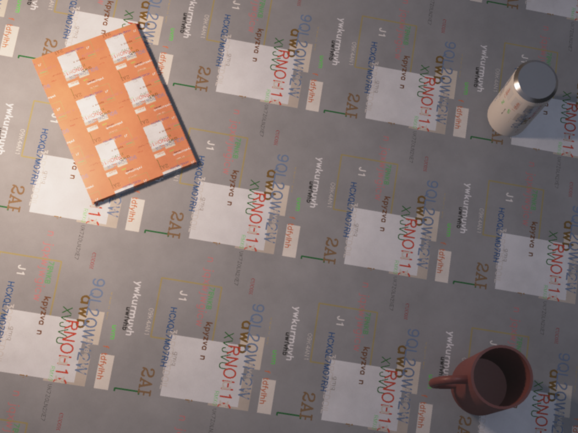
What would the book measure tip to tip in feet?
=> roughly 0.6 ft
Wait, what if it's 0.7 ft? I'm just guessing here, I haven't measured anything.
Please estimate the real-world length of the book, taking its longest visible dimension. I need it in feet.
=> roughly 0.6 ft
